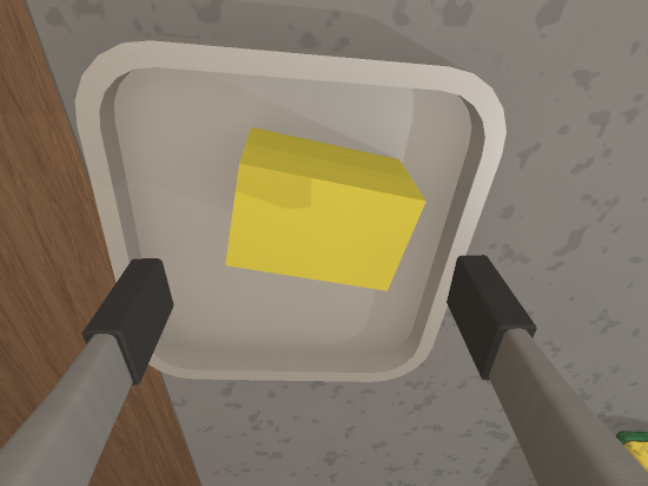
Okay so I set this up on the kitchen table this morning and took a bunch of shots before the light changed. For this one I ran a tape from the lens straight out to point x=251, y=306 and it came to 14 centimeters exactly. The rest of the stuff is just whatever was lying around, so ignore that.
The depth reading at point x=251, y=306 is 14 centimeters.
